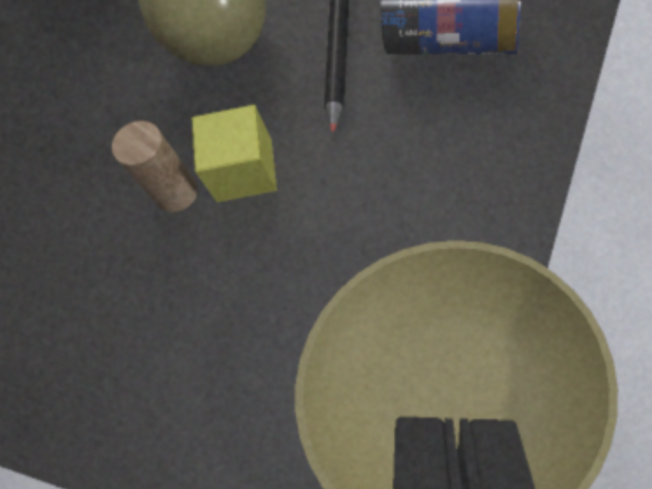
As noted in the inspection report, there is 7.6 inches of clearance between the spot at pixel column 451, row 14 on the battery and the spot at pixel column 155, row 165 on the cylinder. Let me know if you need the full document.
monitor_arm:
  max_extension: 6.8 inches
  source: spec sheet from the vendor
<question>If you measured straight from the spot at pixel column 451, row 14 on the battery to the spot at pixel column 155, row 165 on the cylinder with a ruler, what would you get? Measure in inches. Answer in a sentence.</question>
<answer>As the crow flies, the spot at pixel column 451, row 14 on the battery to the spot at pixel column 155, row 165 on the cylinder is 7.6 inches.</answer>
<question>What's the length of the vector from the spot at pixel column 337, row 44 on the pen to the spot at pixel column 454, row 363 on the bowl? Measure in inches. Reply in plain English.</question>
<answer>Straight-line distance, the spot at pixel column 337, row 44 on the pen to the spot at pixel column 454, row 363 on the bowl: 8.8 inches.</answer>
